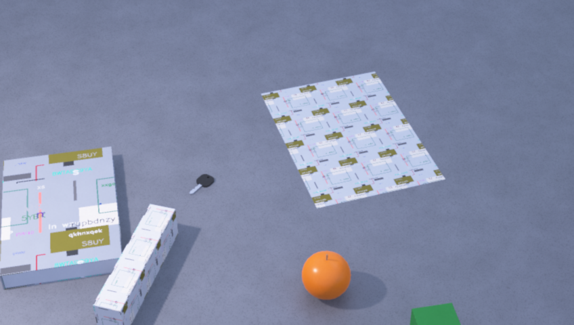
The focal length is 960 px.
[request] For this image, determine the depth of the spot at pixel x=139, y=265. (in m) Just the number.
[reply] 1.28
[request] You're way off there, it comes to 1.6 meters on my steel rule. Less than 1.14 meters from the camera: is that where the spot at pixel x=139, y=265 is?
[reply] No
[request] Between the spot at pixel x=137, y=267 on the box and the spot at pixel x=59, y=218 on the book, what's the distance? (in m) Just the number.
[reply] 0.22
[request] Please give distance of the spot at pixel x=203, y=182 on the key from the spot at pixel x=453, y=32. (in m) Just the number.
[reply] 0.75
